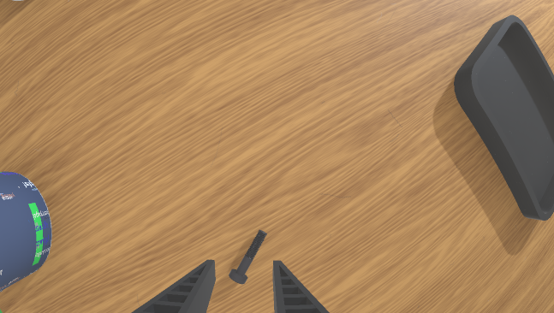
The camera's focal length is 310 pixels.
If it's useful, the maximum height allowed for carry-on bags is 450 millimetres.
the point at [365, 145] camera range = 202 millimetres
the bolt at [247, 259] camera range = 179 millimetres
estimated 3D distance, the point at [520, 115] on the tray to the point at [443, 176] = 116 millimetres
